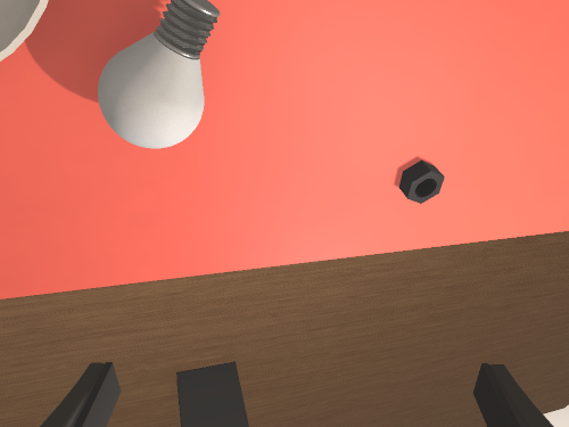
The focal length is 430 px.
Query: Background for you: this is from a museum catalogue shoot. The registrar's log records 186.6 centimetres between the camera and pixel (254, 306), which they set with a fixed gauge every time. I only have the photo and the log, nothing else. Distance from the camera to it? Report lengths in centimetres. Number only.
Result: 186.6
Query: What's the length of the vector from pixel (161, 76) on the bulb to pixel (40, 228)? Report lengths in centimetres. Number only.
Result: 15.6
